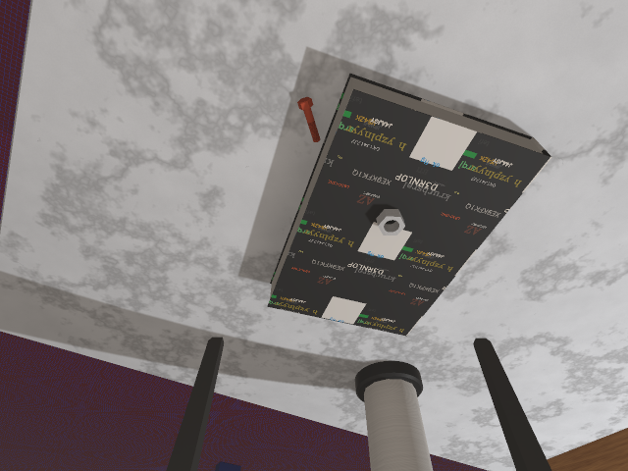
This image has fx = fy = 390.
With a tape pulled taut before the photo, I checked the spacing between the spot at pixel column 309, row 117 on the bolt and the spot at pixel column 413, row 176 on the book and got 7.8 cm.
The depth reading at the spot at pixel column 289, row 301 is 33.8 cm.
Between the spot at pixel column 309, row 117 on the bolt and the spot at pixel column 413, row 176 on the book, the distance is 7.8 cm.
